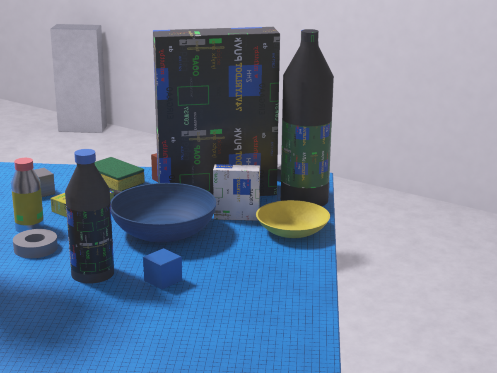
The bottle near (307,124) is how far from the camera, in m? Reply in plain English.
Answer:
Depth: 1.5 meters.
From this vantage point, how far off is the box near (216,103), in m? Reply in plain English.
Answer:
Roughly 1.6 meters.
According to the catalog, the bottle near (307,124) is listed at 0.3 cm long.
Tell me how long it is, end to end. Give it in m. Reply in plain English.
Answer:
I think there's been a mix-up: it looks like 0.3 meters, not 0.3 cm.
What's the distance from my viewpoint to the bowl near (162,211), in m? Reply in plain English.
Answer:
It's roughly 1.5 meters from the lens.
